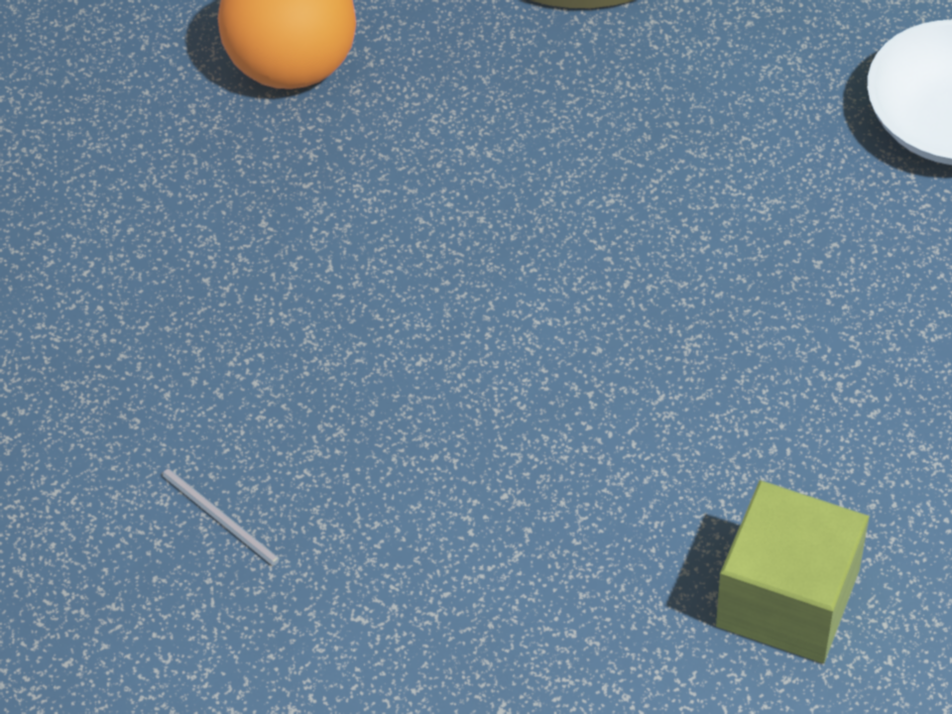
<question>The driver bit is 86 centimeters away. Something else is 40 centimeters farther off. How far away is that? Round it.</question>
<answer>126 centimeters</answer>
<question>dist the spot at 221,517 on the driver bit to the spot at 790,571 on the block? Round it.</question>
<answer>23 centimeters</answer>
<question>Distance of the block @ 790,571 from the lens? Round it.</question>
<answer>80 centimeters</answer>
